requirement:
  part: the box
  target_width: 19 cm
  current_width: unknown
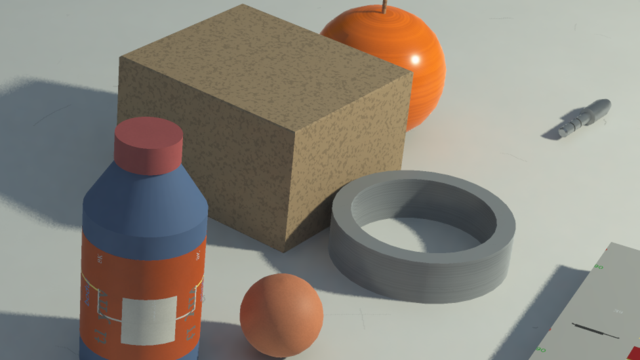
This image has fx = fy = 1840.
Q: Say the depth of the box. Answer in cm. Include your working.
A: Physical size ≈ 14.8 cm
Endpoints: (119, 70), (374, 173)
Apparent size = √((374 − 119)² + (173 − 70)²) = 275 px
Distance = focal length × physical size / apparent size = 1840 × 14.8 / 275 = 99.0 cm
